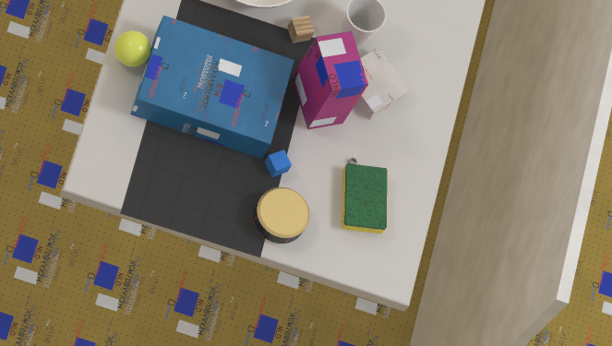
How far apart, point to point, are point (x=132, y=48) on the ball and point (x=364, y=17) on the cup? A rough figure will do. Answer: 0.4 m.
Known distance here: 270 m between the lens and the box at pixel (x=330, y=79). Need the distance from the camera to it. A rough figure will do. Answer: That 270 m doesn't fit this picture. I'd estimate 4 m.
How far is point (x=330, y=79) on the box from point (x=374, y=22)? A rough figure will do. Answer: 0.2 m.
